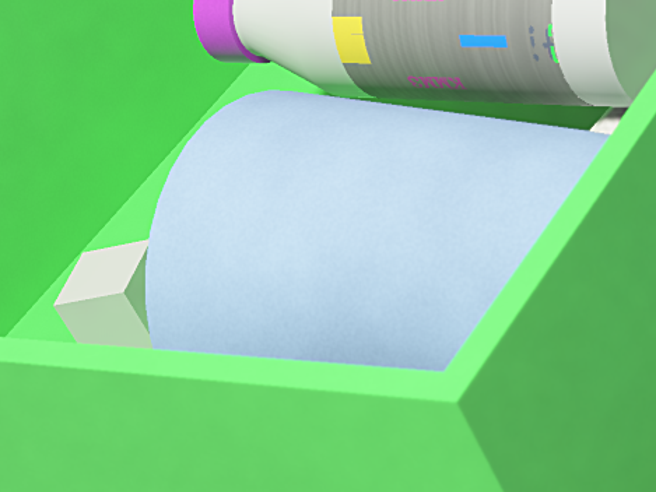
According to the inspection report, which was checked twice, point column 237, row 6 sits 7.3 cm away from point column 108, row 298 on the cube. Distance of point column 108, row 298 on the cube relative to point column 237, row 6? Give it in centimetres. 7.3 cm.
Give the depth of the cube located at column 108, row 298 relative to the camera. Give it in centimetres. 46.8 cm.
